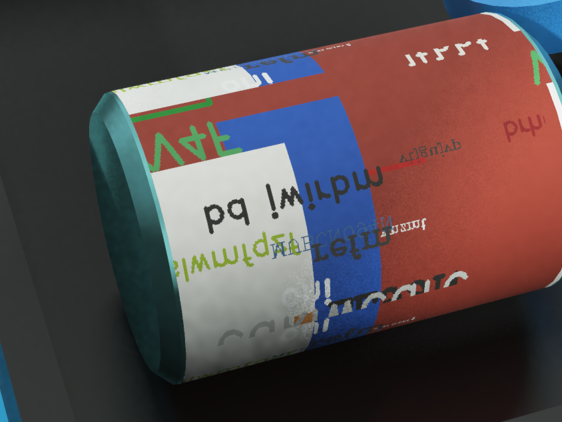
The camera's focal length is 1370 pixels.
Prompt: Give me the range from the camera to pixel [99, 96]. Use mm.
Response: That's 436 millimeters.

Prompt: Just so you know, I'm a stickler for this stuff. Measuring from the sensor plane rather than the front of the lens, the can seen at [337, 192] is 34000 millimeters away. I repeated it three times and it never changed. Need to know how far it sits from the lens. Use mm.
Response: That 34000 millimeters doesn't fit this picture. I'd estimate 314 millimeters.

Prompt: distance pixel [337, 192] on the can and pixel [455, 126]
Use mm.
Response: I'd say 33 millimeters.

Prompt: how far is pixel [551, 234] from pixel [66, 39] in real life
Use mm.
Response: Around 194 millimeters.

